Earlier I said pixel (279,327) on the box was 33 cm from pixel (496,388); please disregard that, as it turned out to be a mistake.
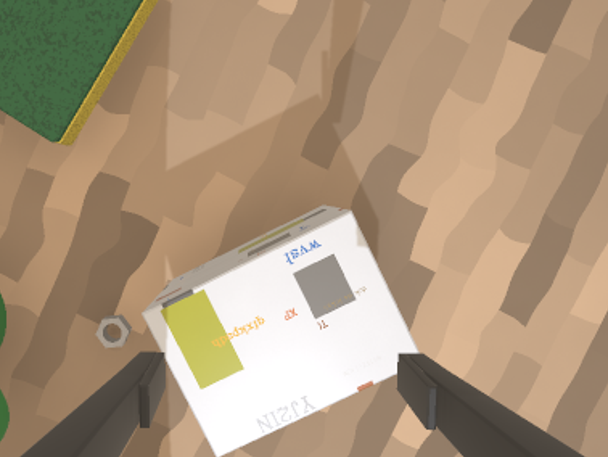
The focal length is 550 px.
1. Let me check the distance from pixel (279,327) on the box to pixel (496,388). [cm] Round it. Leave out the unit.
16
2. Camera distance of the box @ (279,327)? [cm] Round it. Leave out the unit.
22
